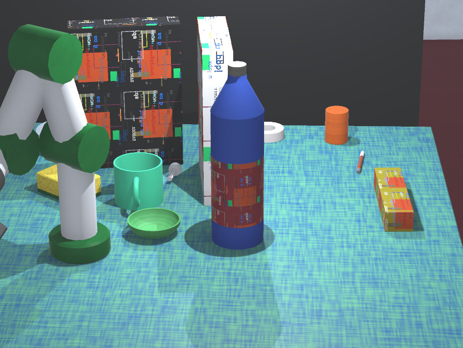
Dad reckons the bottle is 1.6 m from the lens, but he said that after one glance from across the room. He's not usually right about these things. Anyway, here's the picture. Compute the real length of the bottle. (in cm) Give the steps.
Depth ~ 214.8 cm
Opposite edges: (237, 61), (237, 249)
Size in pixels = 249 - 61 = 188 px
Focal length ~ 1310 px
True size = depth * size in pixels / focal length = 214.8 * 188 / 1310 = 30.8 cm
